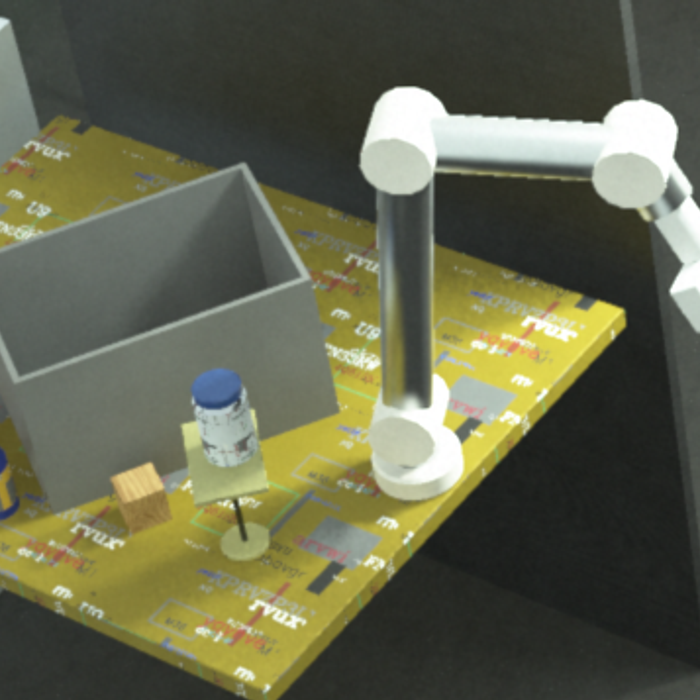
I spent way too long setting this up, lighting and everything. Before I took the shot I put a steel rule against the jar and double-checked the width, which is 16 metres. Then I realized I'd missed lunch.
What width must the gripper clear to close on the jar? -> It looks closer to 0.06 metres, so I'd double-check that 16 metres.
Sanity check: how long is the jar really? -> ~0.11 metres
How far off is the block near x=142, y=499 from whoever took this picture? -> ~4.27 metres
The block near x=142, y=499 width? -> ~0.06 metres
